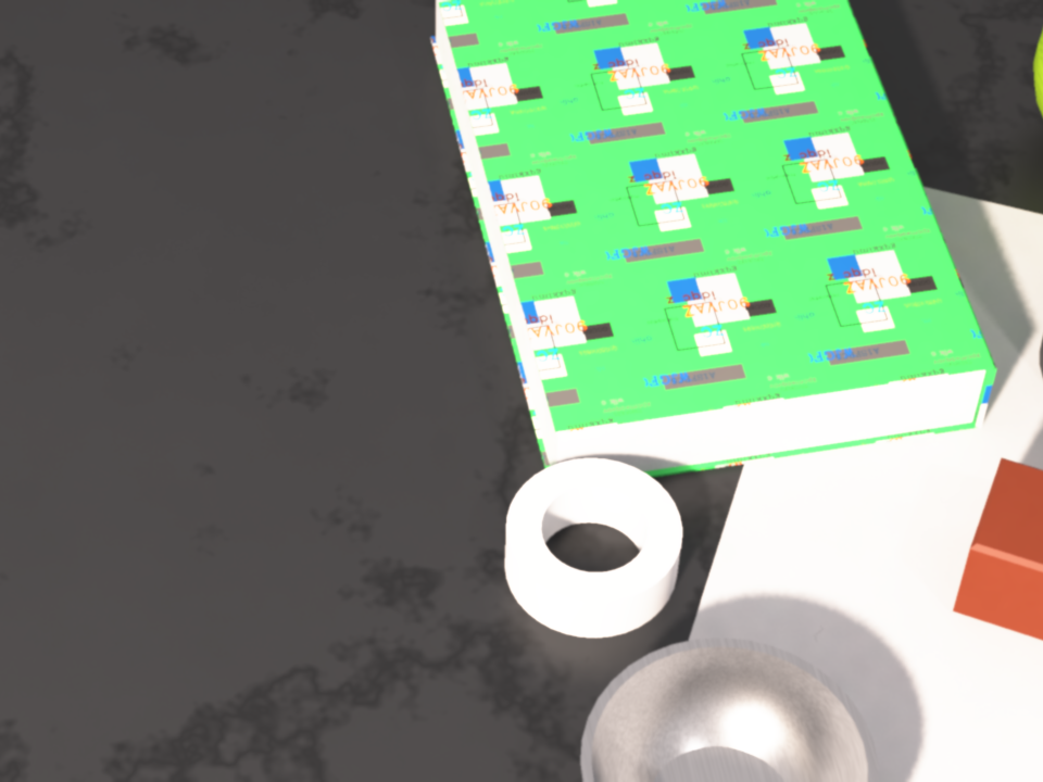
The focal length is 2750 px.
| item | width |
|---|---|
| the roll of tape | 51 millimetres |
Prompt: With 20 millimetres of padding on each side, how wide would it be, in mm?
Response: 91 millimetres

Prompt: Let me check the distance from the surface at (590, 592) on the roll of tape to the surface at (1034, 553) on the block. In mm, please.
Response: approximately 128 millimetres

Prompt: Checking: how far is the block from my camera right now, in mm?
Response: approximately 791 millimetres

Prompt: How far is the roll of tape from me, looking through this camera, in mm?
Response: approximately 804 millimetres

